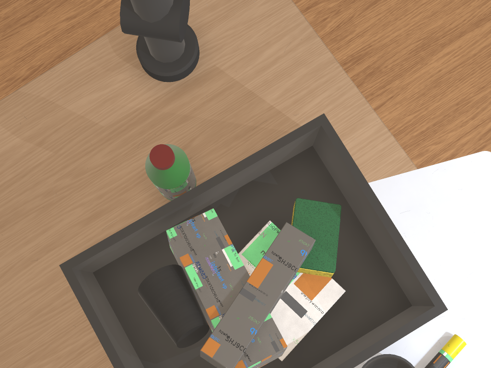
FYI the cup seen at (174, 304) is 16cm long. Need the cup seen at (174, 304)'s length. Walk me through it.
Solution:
Actual span: about 16.0 cm, as given
Answer: 16.0 cm
